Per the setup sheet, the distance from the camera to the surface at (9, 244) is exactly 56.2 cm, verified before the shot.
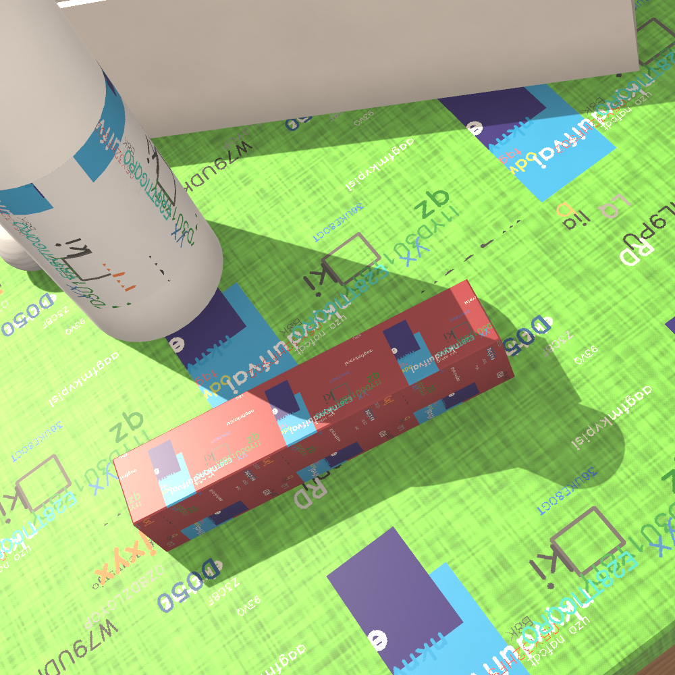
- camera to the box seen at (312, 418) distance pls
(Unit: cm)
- about 47.1 cm
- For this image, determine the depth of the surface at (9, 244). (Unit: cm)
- 56.2 cm
